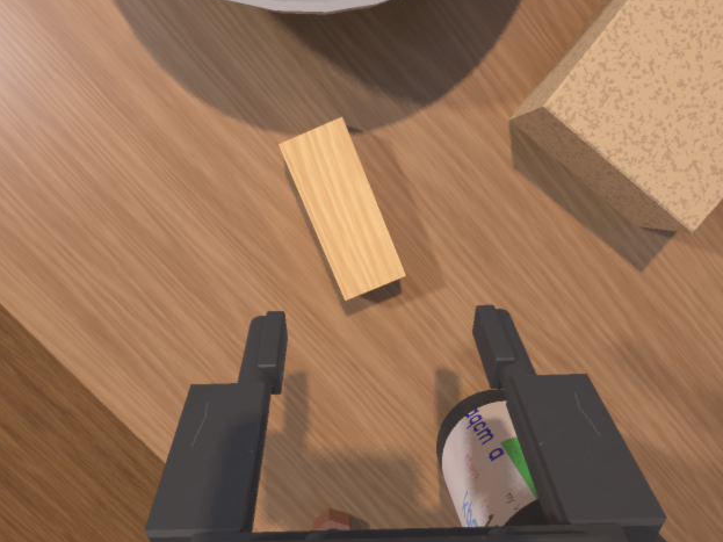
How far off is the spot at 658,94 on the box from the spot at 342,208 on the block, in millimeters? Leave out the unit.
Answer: 129
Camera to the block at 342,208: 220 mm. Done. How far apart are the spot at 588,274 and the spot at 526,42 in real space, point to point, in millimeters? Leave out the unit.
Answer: 112
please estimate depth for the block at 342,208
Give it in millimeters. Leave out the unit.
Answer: 220
